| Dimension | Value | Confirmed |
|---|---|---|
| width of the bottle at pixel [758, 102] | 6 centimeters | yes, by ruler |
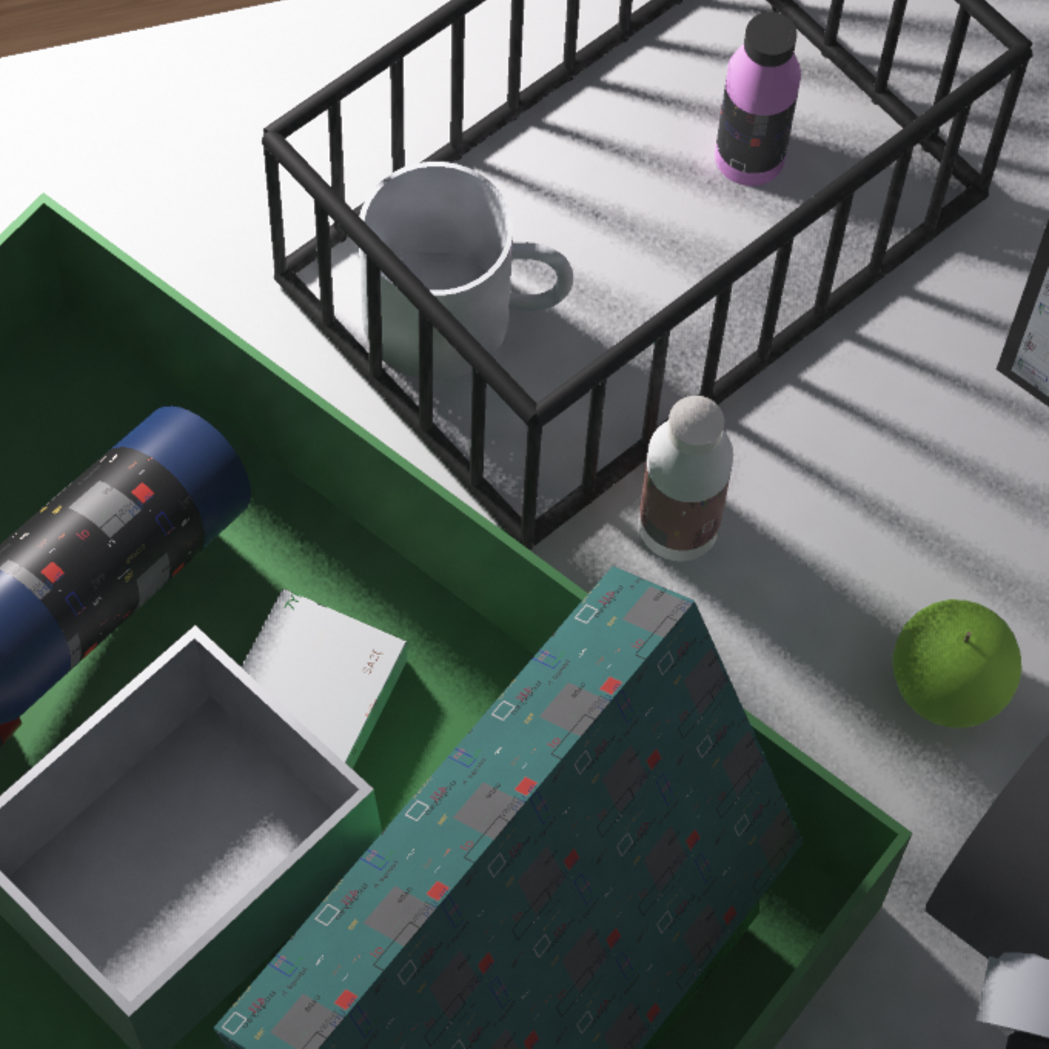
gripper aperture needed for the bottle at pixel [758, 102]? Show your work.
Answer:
True size ≈ 6.0 cm (from the question)
Answer: 6.0 cm
